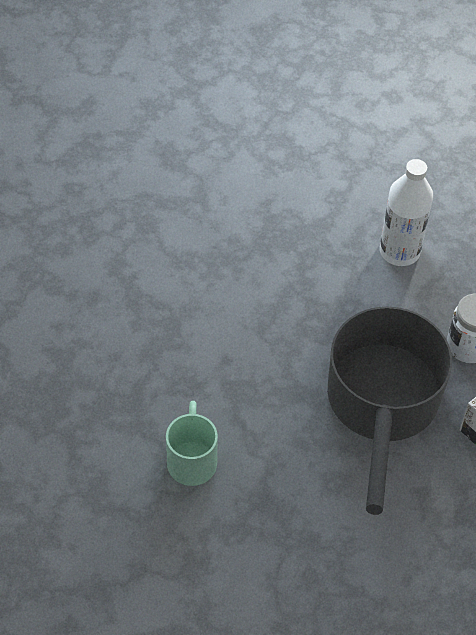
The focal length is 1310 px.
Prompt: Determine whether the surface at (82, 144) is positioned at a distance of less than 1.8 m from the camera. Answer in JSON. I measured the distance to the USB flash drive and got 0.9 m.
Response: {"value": false}

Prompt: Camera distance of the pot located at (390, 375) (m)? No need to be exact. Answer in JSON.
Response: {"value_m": 1.9}

